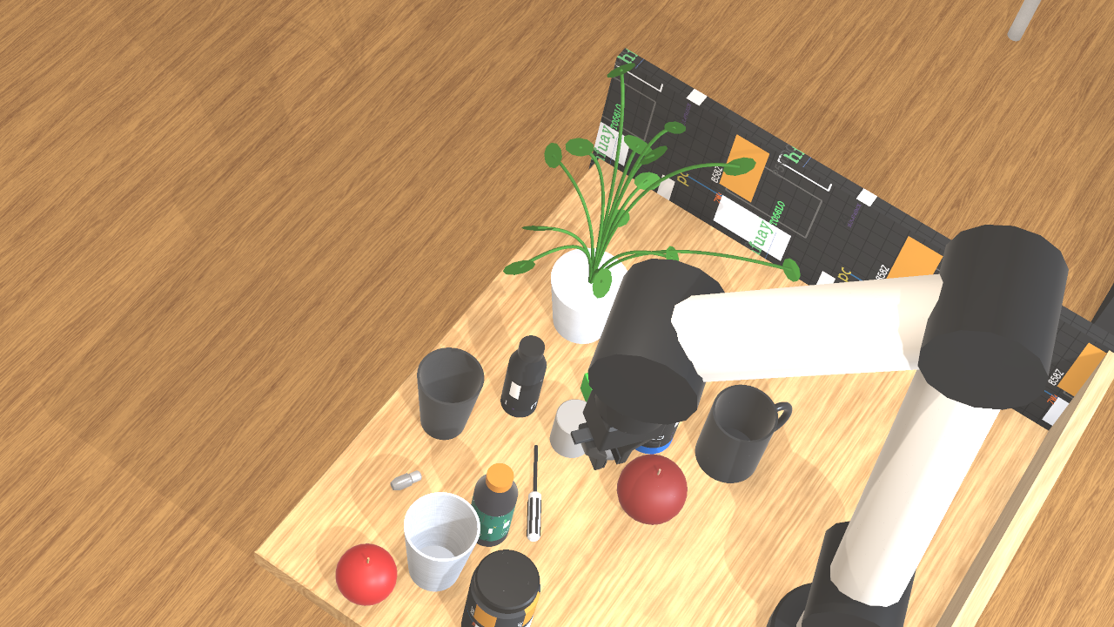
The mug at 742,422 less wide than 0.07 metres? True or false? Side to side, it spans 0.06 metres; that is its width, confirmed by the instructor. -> true
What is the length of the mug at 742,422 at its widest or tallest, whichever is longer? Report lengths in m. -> It's 0.1 metres long.
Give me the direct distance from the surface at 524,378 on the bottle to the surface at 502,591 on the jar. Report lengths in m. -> I get 0.23 metres.
